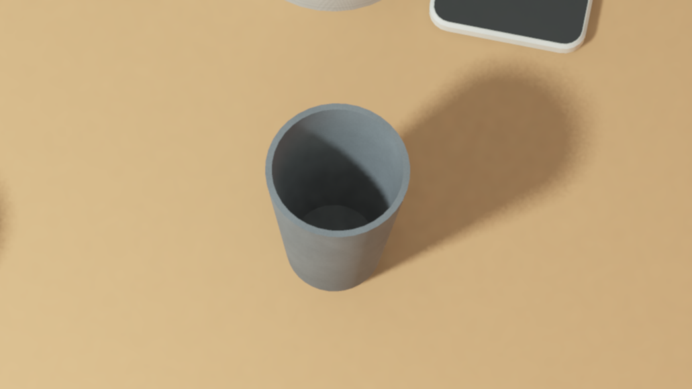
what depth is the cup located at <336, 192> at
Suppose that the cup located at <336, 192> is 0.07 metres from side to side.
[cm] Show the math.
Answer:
True span ~ 7.0 cm (given)
Endpoints: (265, 168), (395, 219)
Apparent span = sqrt((395 - 265)**2 + (219 - 168)**2) = 140 px
Focal length ~ 3250 px
Distance from the camera = focal length * true span / apparent span = 3250 * 7.0 / 140 = 162.5 cm
